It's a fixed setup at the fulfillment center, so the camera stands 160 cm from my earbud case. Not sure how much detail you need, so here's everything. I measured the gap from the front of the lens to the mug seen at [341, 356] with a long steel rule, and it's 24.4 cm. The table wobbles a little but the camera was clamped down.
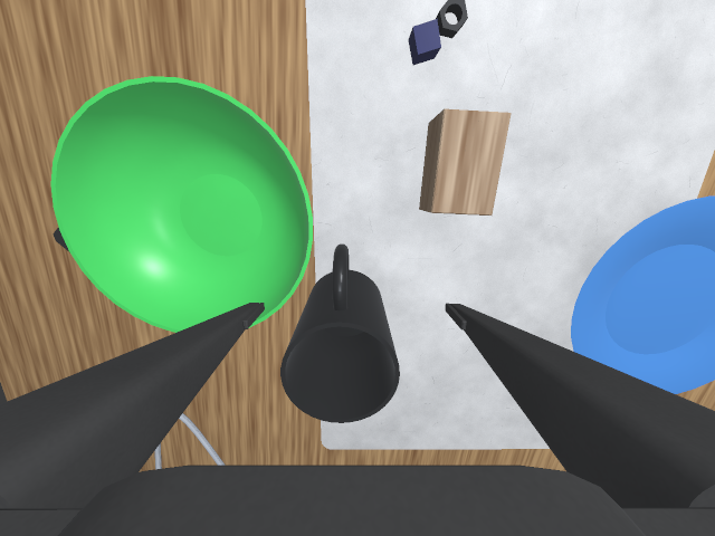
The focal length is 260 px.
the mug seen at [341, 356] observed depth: 24.4 cm
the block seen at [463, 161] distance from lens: 19.5 cm
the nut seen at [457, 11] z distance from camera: 20 cm
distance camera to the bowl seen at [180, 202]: 23.8 cm
